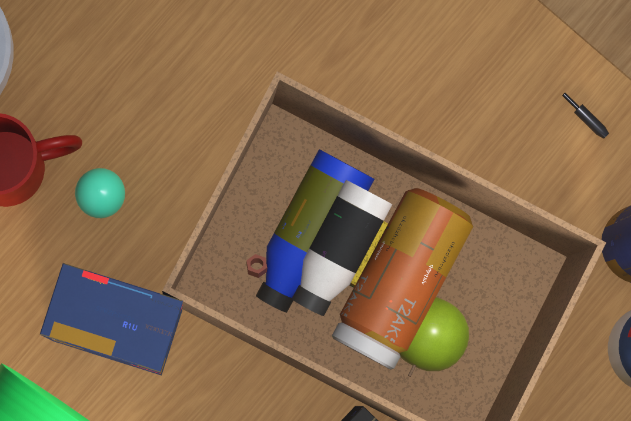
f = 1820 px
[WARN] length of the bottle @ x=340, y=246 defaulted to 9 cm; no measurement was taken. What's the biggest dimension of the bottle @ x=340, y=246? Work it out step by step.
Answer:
Depth ≈ 146.8 cm
Edges: (307, 308), (369, 192)
Size in pixels = √((369 − 307)² + (308 − 192)²) = 132 px
Actual size = depth × size in pixels / focal length = 146.8 × 132 / 1820 = 10.6 cm
